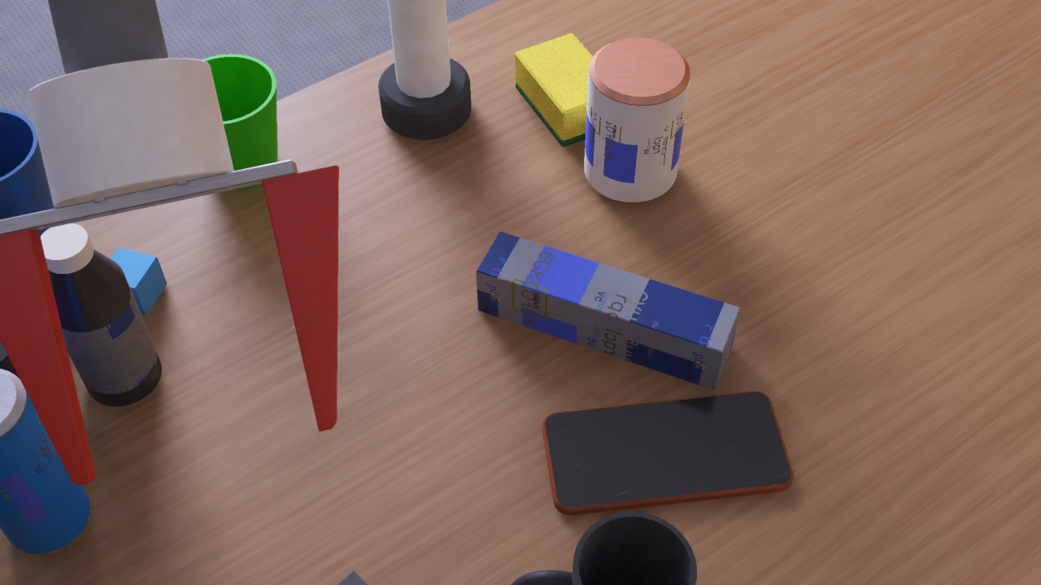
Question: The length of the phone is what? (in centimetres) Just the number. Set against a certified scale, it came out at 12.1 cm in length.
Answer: 12.1

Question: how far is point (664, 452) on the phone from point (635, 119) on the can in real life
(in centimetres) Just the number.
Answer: 18.9

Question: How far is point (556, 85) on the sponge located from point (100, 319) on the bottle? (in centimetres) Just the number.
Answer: 31.6

